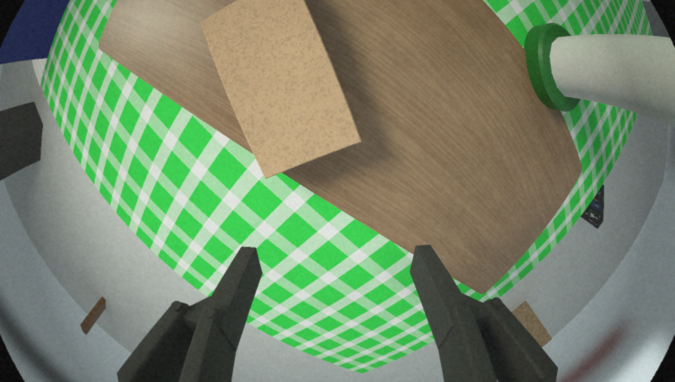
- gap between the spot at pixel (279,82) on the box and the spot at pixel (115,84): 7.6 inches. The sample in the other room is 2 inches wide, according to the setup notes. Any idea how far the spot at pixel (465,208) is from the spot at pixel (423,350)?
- Approx. 71.1 inches
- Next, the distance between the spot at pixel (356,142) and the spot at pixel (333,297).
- Approx. 6.8 inches
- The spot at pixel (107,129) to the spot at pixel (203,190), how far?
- Approx. 5.8 inches
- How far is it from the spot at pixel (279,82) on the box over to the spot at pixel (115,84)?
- 7.6 inches
